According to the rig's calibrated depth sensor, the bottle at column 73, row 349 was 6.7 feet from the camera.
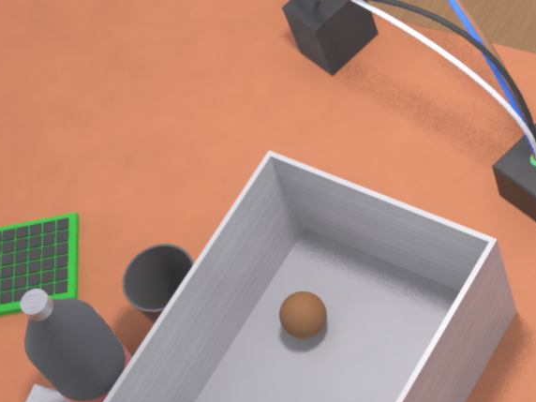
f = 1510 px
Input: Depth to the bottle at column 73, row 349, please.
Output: 6.7 feet
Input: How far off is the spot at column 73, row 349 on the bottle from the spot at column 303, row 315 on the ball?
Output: 1.3 feet
